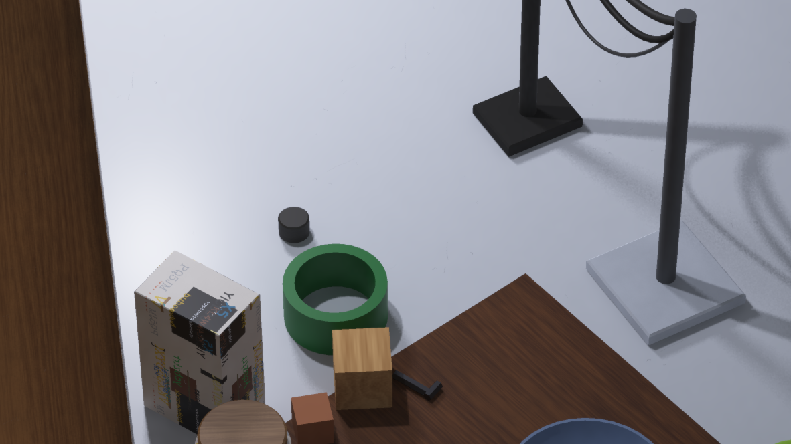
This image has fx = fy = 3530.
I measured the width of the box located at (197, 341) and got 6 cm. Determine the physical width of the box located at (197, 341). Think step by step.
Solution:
Actual size ≈ 6.0 cm, as given
So the width is 6.0 cm.
